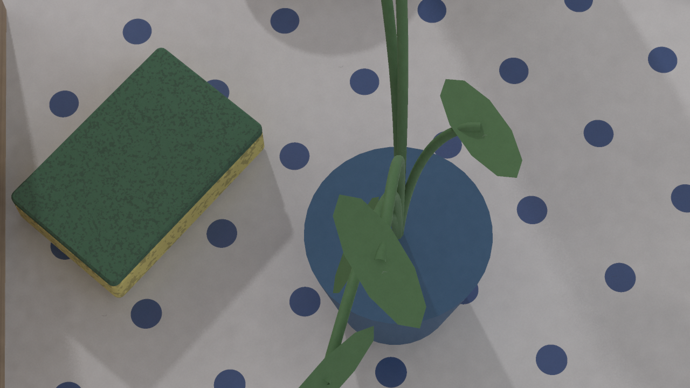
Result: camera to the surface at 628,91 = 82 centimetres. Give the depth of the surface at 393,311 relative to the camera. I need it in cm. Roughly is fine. 51 centimetres.
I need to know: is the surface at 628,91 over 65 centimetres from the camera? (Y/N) Y.
